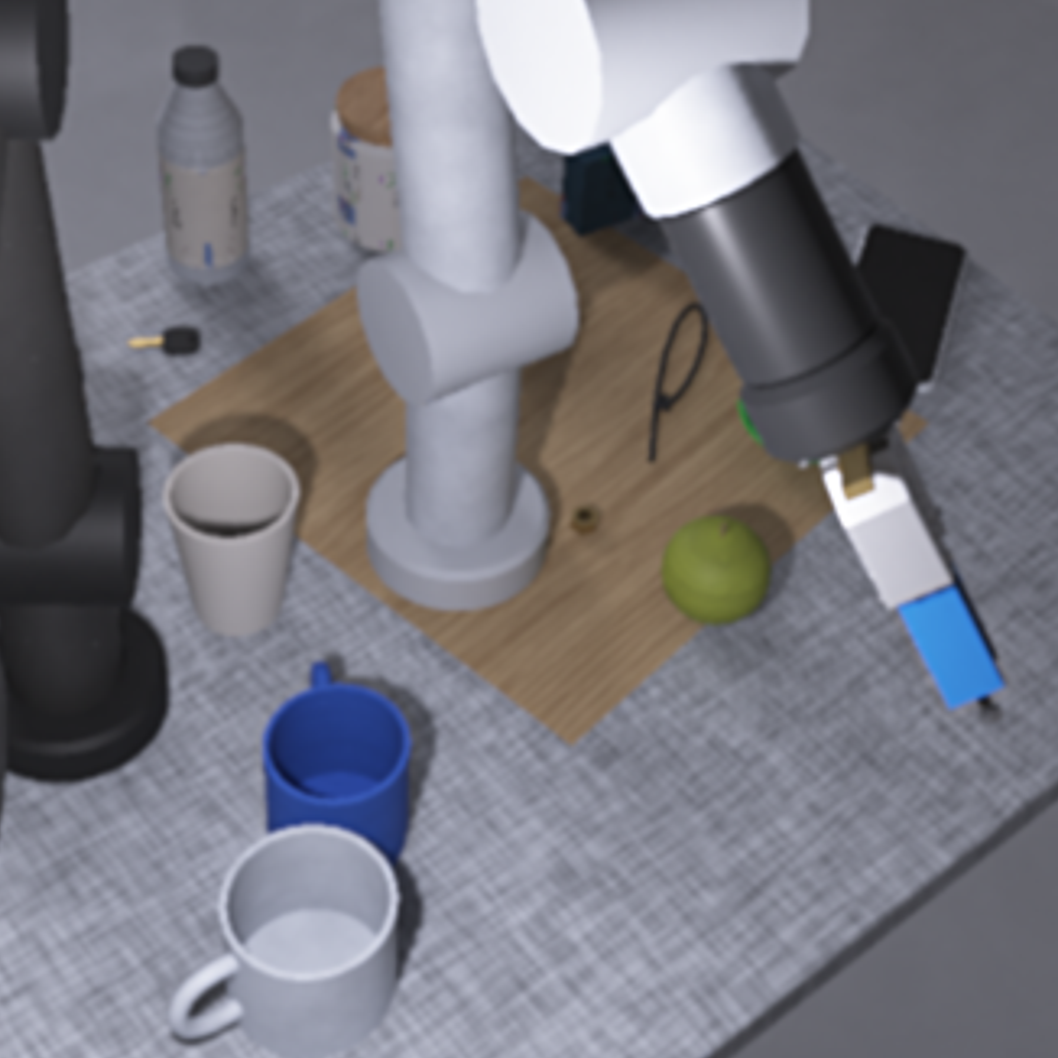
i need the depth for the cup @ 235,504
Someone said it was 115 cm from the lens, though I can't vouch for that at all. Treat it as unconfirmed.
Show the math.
Real span: about 6.2 cm
Edge pixels: (176, 540), (290, 540)
Span in pixels = 290 - 176 = 114 px
Focal length: about 2120 px
Depth = focal length * real span / span in pixels = 2120 * 6.2 / 114 = 115.3 cm
